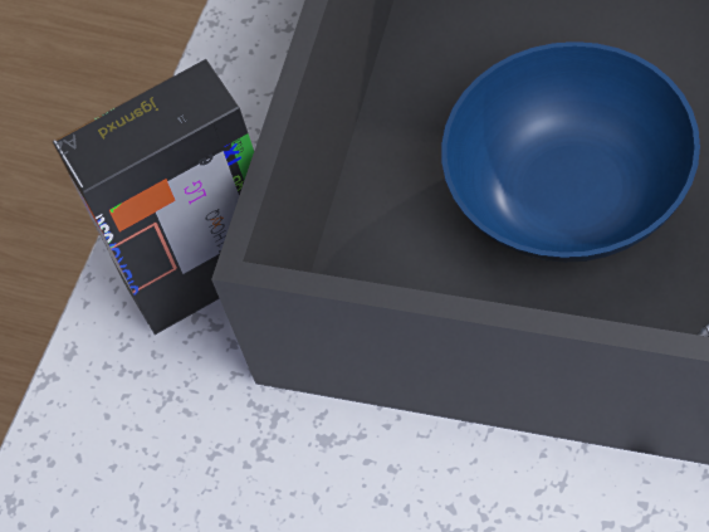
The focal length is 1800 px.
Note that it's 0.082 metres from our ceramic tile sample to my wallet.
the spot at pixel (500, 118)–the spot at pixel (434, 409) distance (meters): 0.183
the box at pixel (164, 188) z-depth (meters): 0.928
